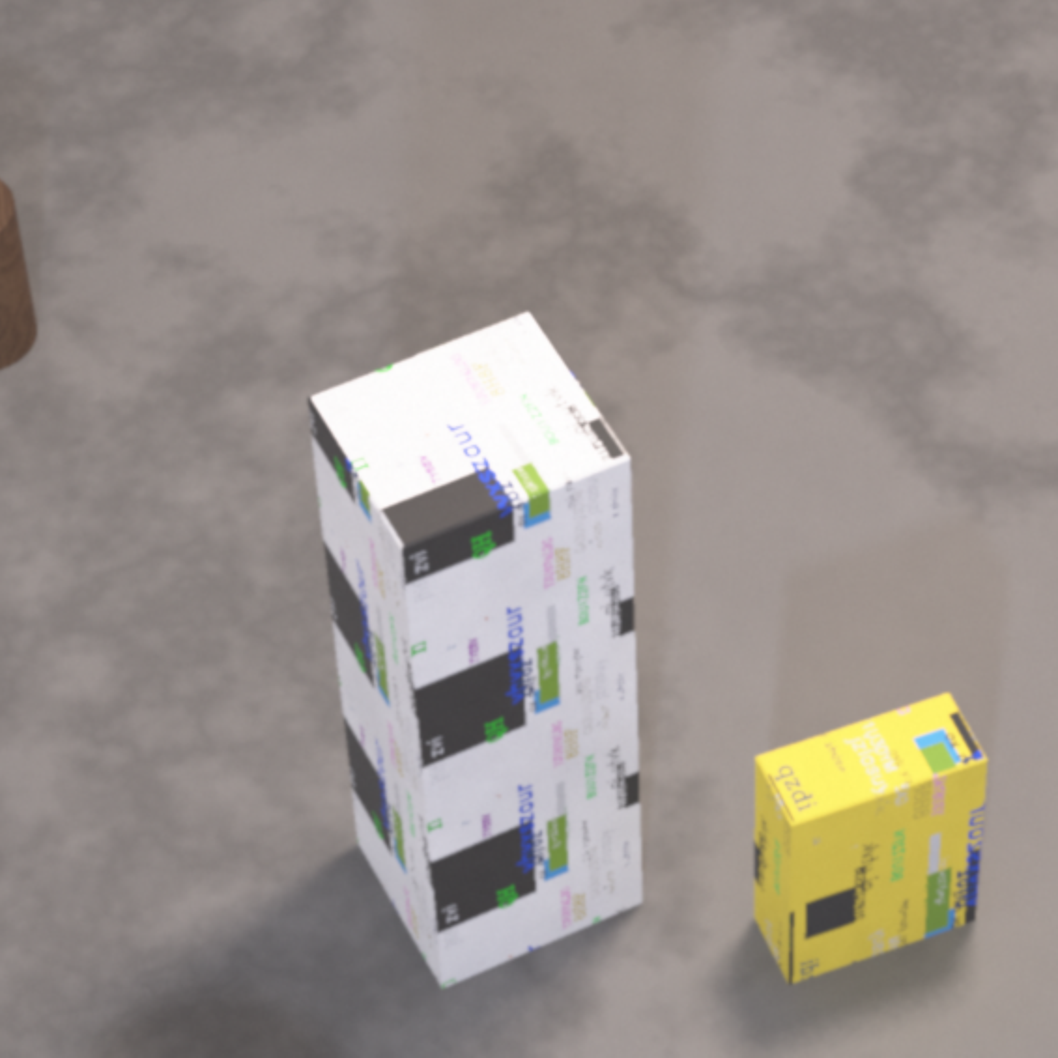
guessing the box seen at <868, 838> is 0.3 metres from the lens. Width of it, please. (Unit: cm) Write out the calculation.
Depth: about 134.1 cm
Edge pixels: (756, 875), (983, 800)
Span in the image = sqrt((983 - 756)^2 + (875 - 800)^2) = 239 px
Focal length: about 4230 px
Real span = depth * span in the image / focal length = 134.1 * 239 / 4230 = 7.6 cm
